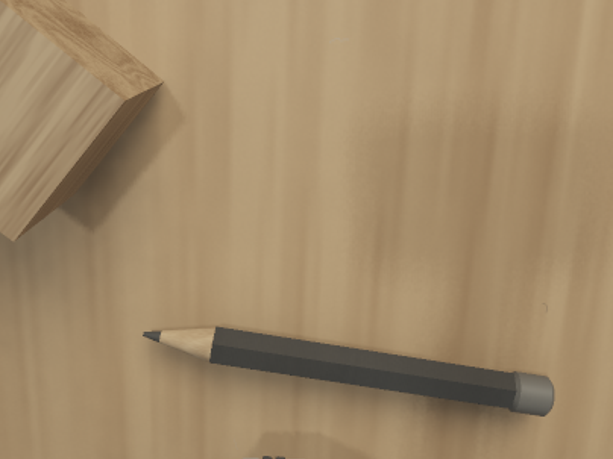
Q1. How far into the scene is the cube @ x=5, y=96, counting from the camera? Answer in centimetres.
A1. 11.4

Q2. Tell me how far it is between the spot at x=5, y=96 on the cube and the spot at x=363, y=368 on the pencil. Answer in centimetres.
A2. 9.2

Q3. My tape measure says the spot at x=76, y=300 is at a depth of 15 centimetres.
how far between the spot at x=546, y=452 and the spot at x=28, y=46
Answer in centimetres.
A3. 13.9

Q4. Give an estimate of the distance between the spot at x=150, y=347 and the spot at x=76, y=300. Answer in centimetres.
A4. 1.9

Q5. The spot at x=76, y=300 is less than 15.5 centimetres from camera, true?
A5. Yes

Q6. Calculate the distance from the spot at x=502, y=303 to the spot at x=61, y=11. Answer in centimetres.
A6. 10.6

